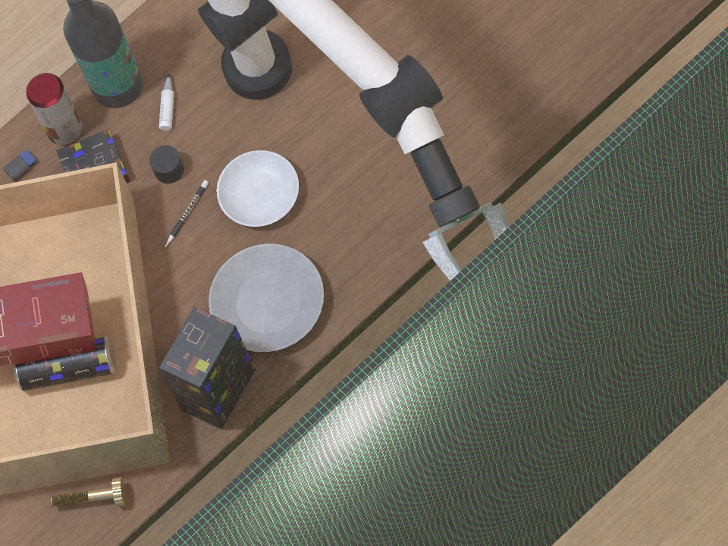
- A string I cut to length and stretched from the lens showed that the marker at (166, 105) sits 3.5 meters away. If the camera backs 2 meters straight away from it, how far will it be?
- 5.5 meters
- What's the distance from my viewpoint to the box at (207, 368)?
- Approx. 3.3 meters
